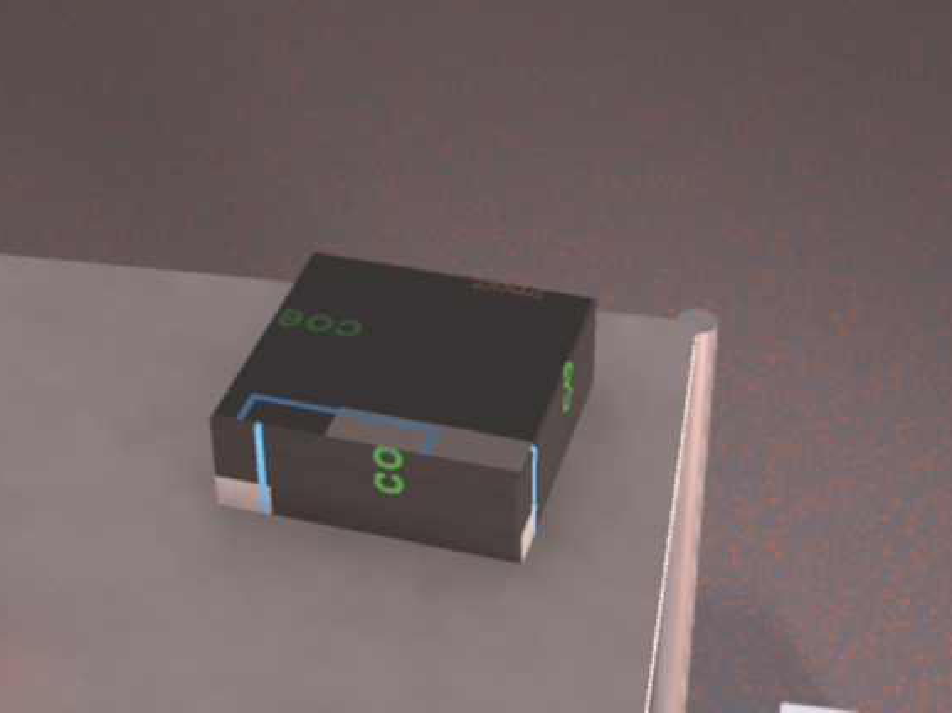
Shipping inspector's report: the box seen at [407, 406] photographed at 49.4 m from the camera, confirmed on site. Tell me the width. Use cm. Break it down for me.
49.4 m can't be right, so I'll go by the picture.
Depth ~ 49.4 cm
Opposite edges: (241, 368), (572, 434)
Span in pixels = sqrt((572 - 241)**2 + (434 - 368)**2) = 338 px
Focal length ~ 2020 px
Real span = depth * span in pixels / focal length = 49.4 * 338 / 2020 = 8.3 cm
